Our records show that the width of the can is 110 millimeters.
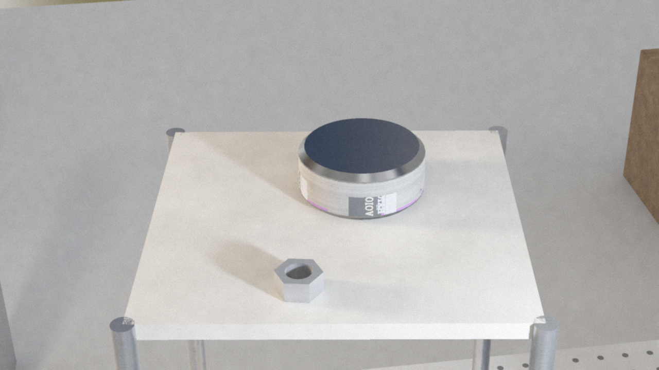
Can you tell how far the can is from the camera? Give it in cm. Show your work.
True size ≈ 11.0 cm, as given
Opposite edges: (298, 169), (424, 169)
Size in pixels = 424 − 298 = 126 px
Focal length ≈ 1110 px
Distance from the camera = focal length × true size / size in pixels = 1110 × 11.0 / 126 = 96.9 cm
